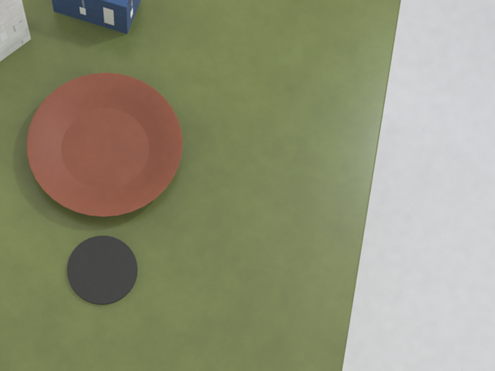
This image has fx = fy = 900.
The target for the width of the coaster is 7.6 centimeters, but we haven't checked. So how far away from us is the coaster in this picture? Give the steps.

Physical span: about 9.3 cm
Edges: (77, 294), (127, 245)
Span in pixels = sqrt((127 - 77)^2 + (294 - 245)^2) = 70 px
Distance = focal length * physical span / span in pixels = 900 * 9.3 / 70 = 119.6 cm
